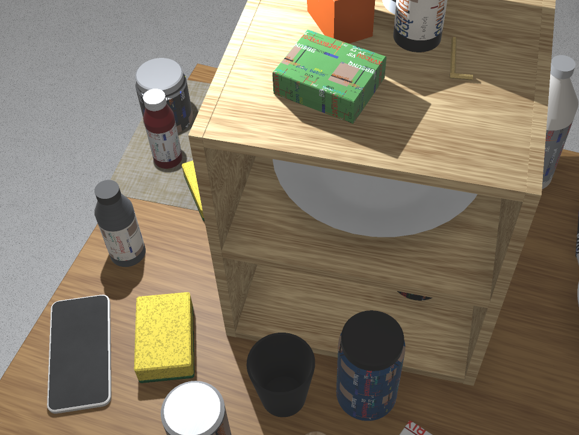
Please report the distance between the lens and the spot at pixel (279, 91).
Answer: 73.8 cm
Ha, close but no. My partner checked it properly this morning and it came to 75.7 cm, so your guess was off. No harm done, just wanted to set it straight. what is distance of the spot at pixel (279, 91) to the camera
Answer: 75.7 cm
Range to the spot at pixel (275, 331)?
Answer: 102.3 cm
